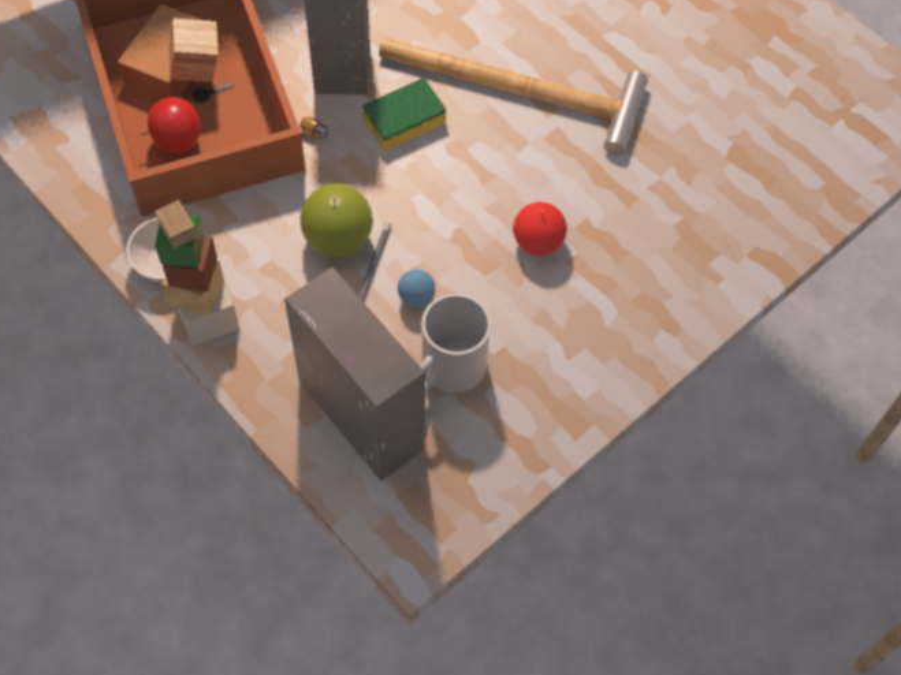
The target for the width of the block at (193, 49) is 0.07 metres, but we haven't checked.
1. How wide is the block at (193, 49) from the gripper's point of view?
Approximately 0.05 metres.
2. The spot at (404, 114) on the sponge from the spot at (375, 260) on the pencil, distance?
~0.19 metres
